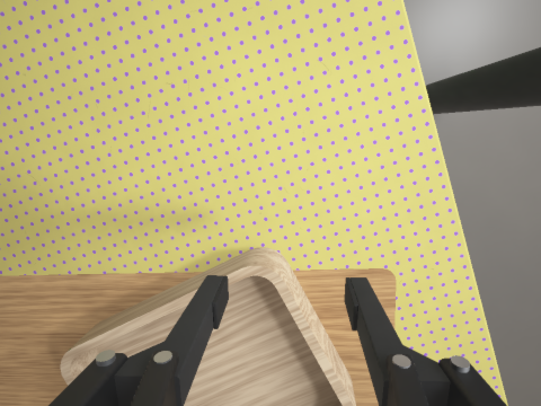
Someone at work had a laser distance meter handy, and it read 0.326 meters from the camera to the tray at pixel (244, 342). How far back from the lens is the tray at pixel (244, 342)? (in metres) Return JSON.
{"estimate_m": 0.326}

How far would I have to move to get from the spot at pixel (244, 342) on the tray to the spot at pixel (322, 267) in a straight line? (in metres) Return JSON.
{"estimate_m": 0.106}

